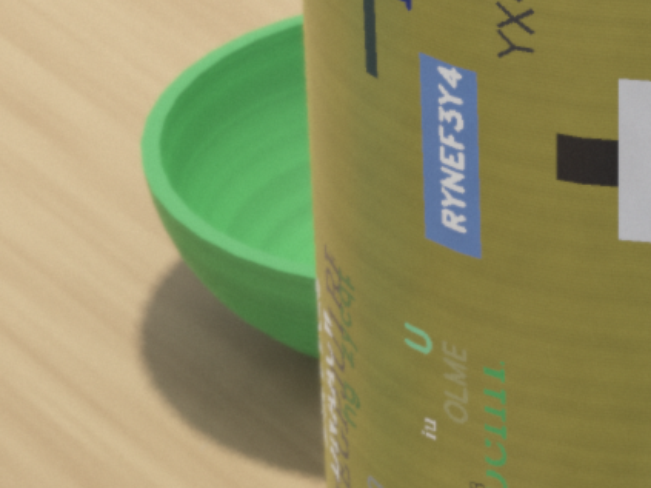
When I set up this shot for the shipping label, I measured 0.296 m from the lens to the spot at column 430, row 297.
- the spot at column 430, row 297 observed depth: 0.296 m
